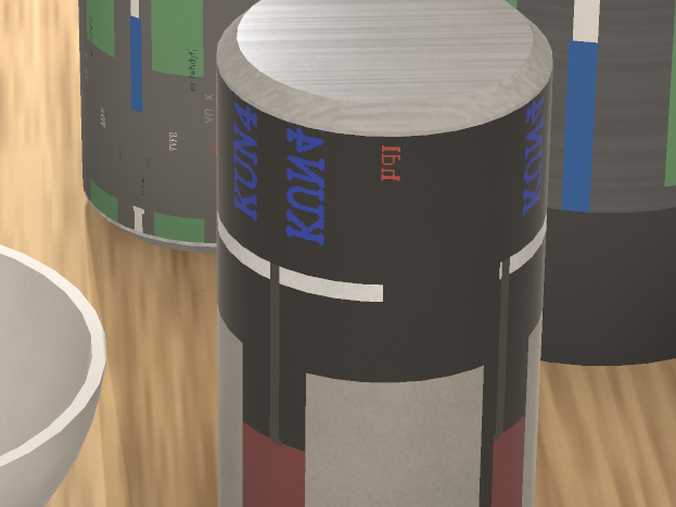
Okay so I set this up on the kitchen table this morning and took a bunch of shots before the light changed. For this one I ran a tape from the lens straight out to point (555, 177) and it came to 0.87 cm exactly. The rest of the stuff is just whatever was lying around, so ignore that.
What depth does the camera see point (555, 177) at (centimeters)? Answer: About 86.4 cm, going by the photo. Is 0.87 cm a typo?
